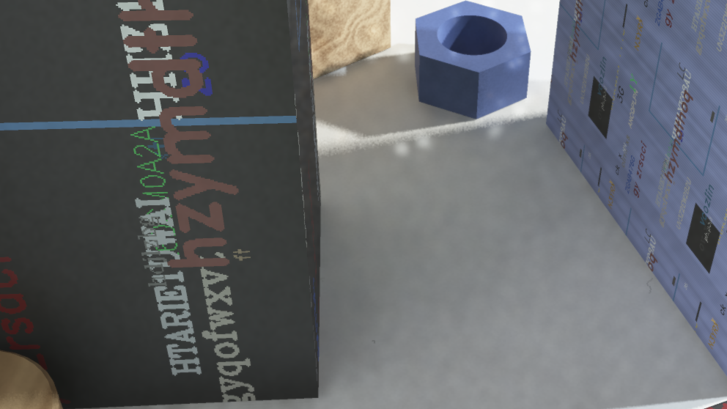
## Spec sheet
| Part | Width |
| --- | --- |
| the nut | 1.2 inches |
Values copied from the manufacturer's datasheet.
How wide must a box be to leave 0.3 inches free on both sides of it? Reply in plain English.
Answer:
That comes to 1.8 inches.
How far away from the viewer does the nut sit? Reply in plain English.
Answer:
The camera is separated from the nut by 11.5 inches.
